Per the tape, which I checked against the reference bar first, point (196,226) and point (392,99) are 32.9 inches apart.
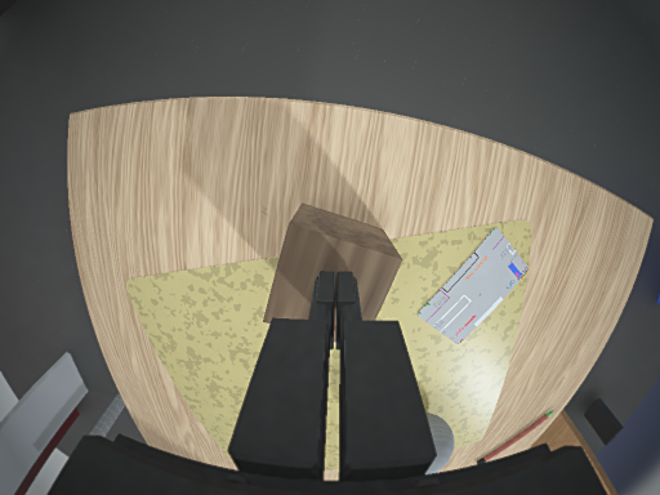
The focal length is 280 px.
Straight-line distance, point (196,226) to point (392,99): 32.9 inches.
